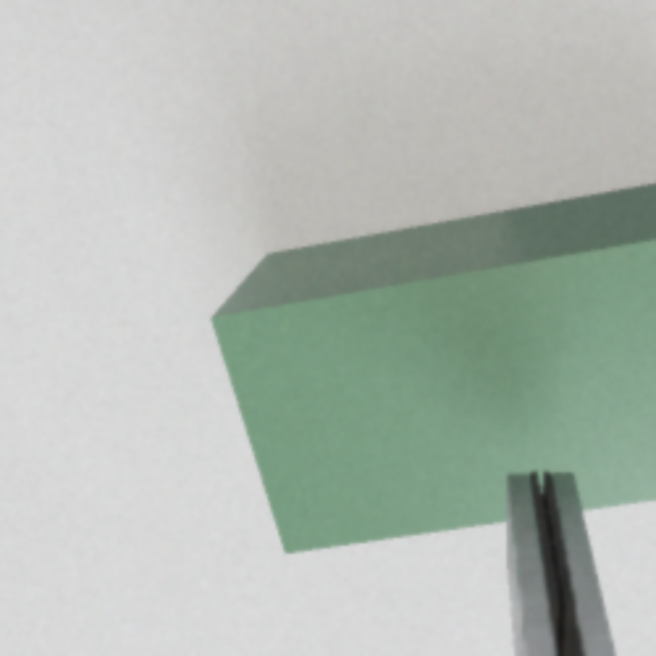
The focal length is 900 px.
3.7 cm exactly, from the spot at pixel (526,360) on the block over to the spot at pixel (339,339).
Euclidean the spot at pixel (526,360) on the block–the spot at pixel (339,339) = 3.7 cm.
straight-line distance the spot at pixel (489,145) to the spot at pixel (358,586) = 12.9 cm.
